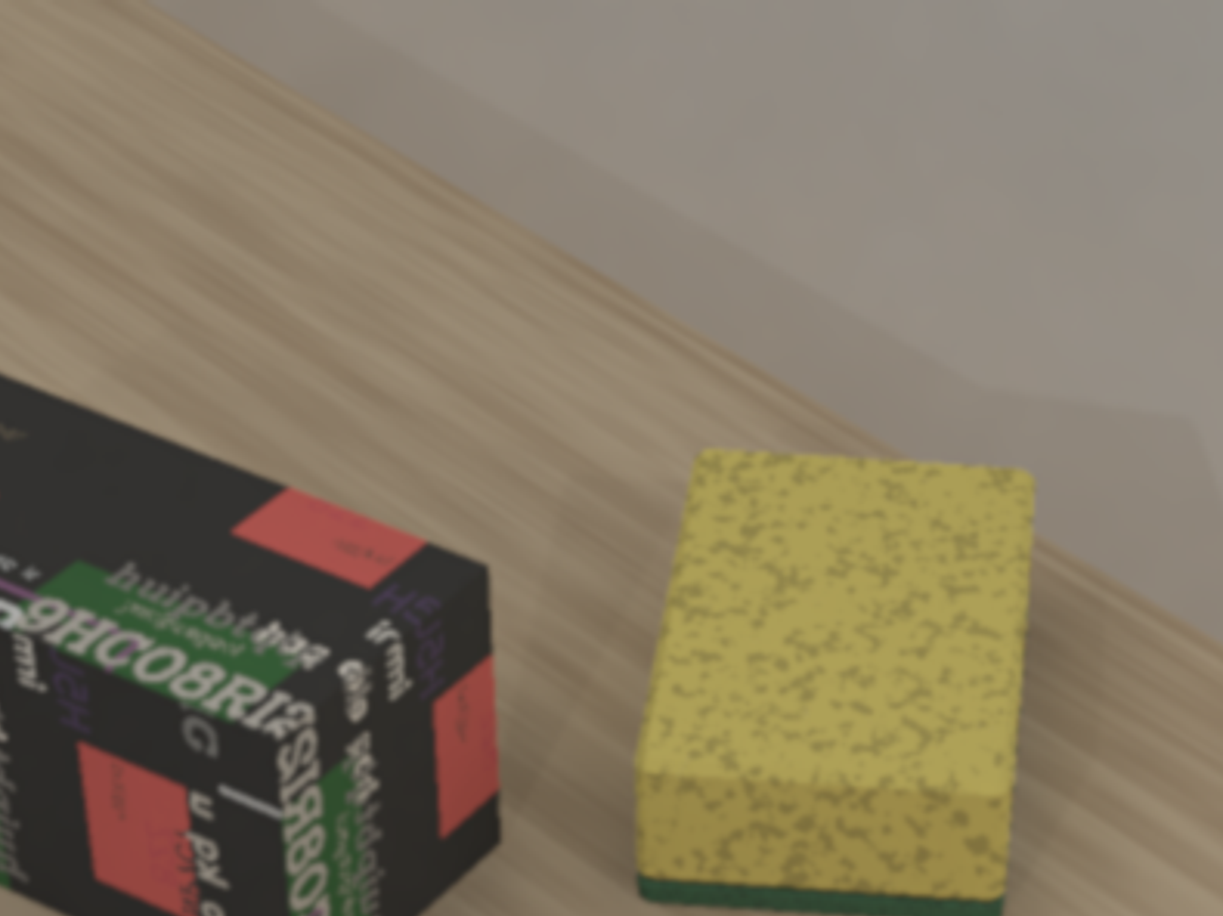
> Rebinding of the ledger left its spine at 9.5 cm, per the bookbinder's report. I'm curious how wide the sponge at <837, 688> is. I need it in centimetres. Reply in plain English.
The width of the sponge at <837, 688> is 7.3 cm.
